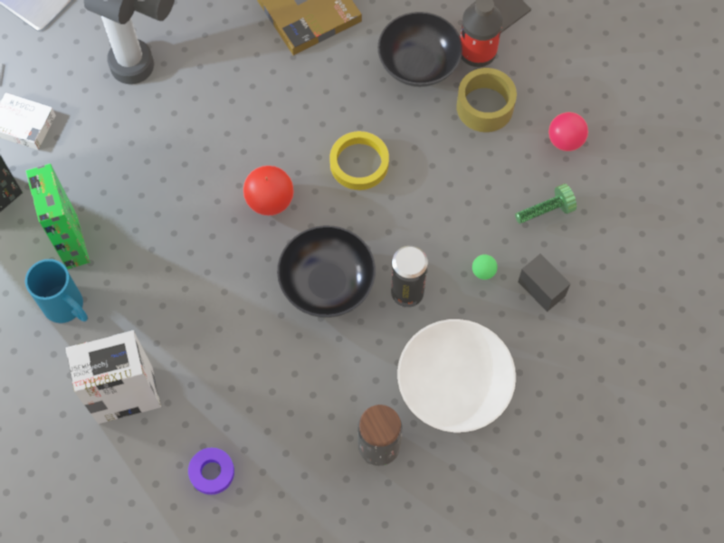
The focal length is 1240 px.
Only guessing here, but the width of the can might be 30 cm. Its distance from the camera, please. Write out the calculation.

True span ≈ 5.1 cm
Opposite edges: (392, 275), (425, 278)
Span in pixels = sqrt((425 - 392)^2 + (278 - 275)^2) = 33 px
Distance = focal length * true span / span in pixels = 1240 * 5.1 / 33 = 191.6 cm
